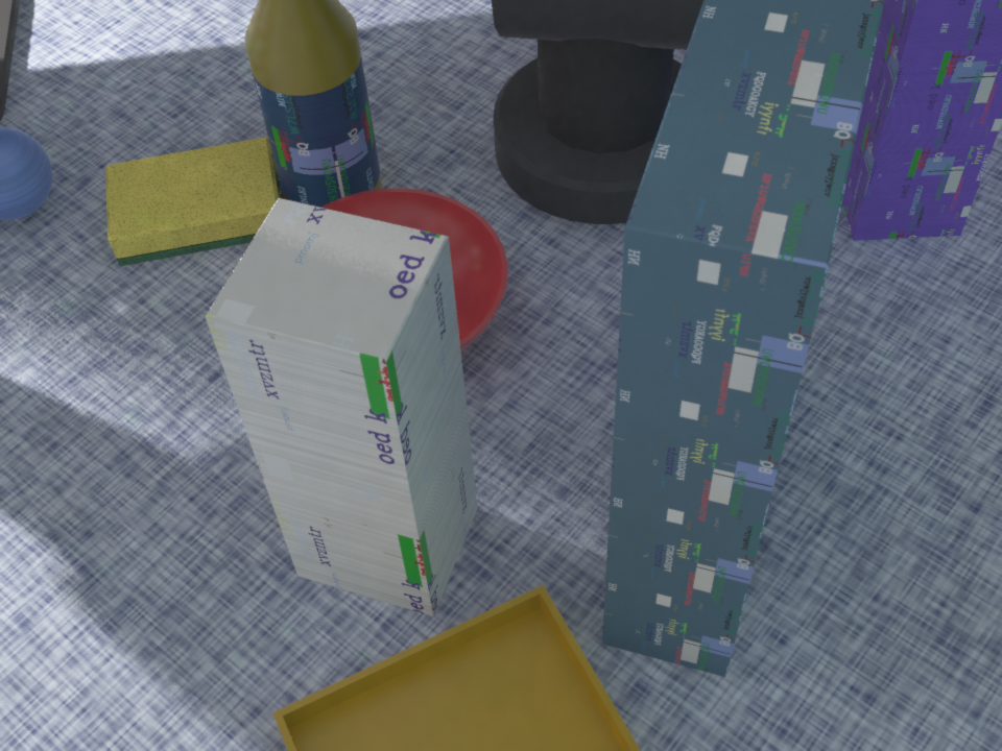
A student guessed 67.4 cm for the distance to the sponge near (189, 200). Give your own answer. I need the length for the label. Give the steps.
Distance ≈ 75.8 cm
Opposite edges: (107, 216), (279, 186)
Size in pixels = sqrt((279 - 107)^2 + (216 - 186)^2) = 175 px
Focal length ≈ 1250 px
True size = distance * size in pixels / focal length = 75.8 * 175 / 1250 = 10.6 cm
